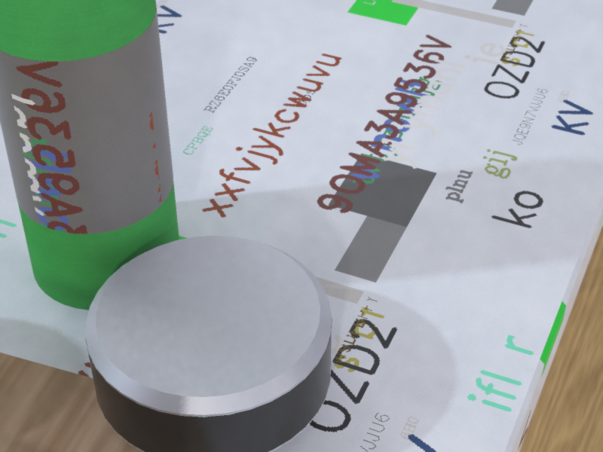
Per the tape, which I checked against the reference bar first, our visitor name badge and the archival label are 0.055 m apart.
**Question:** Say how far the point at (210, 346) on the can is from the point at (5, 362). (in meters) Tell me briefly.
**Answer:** My estimate is 0.09 m.

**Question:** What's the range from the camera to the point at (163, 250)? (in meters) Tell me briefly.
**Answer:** About 0.425 m.

